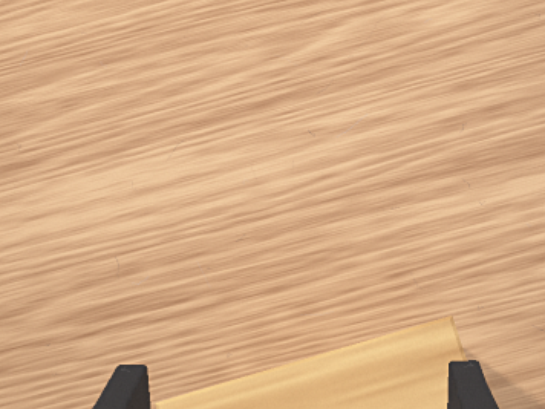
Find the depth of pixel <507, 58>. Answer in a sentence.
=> It's roughly 29.3 cm from the lens.
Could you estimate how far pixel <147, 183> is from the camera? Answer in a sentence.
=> The camera is 30.9 cm from pixel <147, 183>.
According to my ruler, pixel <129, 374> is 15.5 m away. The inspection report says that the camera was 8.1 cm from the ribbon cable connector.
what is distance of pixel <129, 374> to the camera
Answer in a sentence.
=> About 15.5 cm, going by the photo. Is 15.5 m a typo?
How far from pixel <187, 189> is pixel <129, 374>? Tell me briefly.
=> Around 15.6 cm, point to point.
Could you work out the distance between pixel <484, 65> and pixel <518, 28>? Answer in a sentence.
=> That's roughly 2.4 cm.
